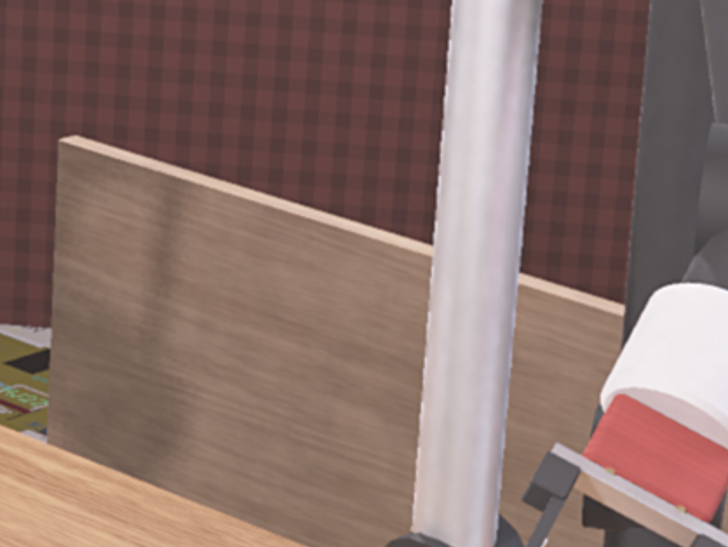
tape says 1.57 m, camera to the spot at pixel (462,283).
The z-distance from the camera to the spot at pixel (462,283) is 1.57 m.
